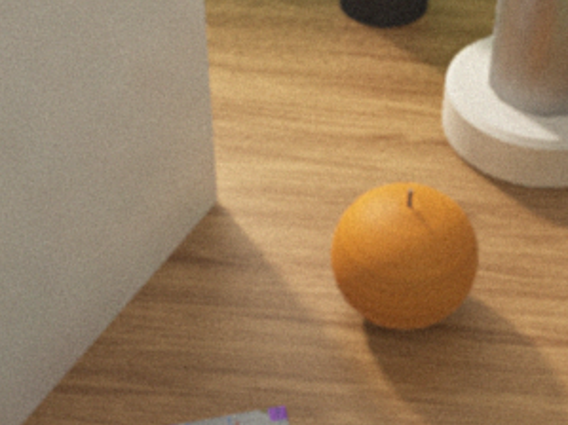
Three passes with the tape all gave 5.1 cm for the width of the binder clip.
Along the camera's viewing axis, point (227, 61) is 74.2 cm out.
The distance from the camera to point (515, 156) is 63.9 cm.
